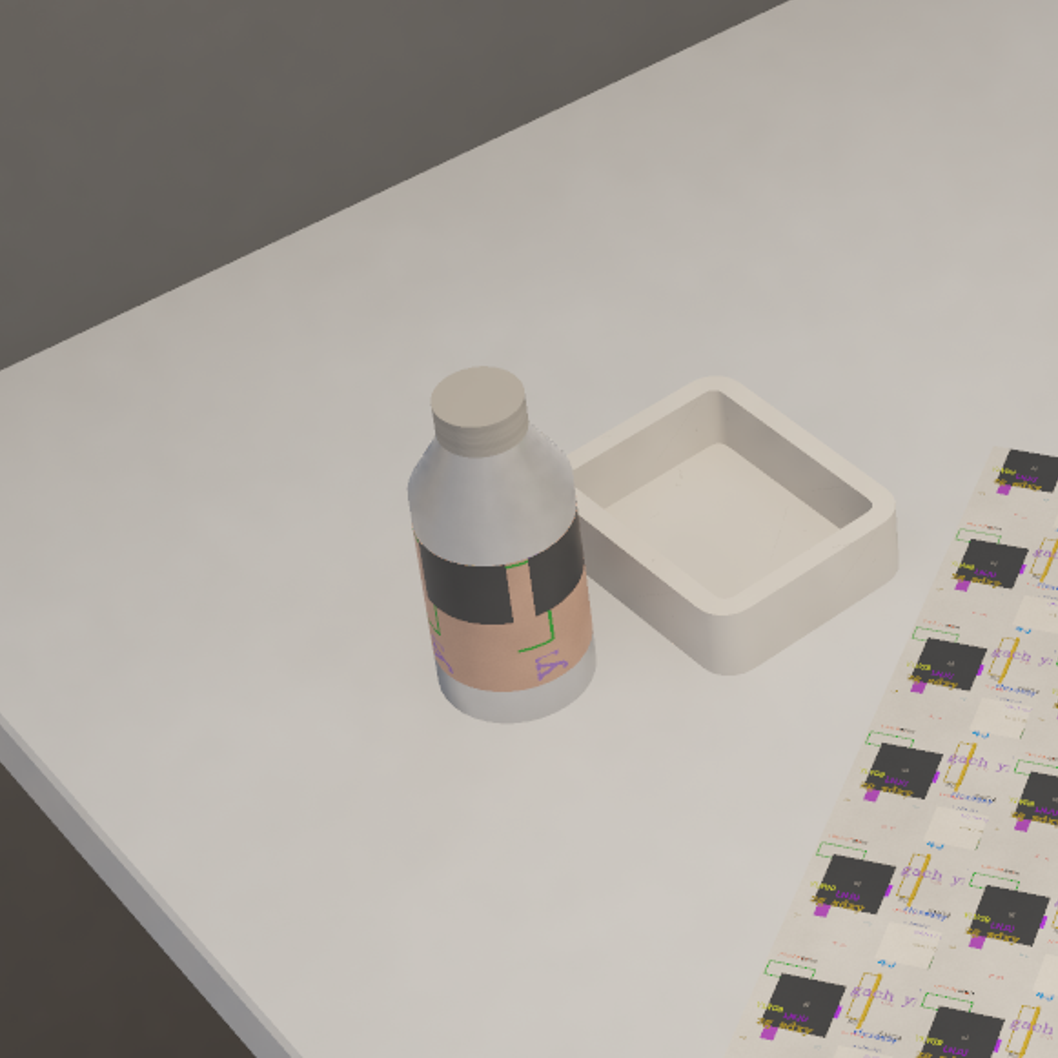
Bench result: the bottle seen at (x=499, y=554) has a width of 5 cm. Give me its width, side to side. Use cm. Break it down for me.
True span ~ 5.0 cm (from the question)
Answer: 5.0 cm
